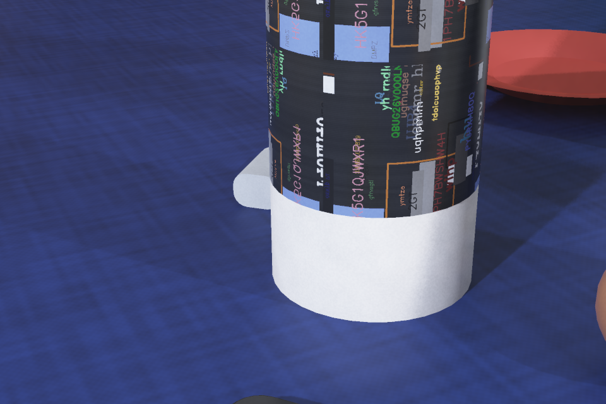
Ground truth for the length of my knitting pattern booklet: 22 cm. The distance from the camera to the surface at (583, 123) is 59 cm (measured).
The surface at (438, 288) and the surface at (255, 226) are 11.5 cm apart.
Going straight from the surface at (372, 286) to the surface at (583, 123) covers 28.6 cm.
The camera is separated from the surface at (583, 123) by 59 cm.
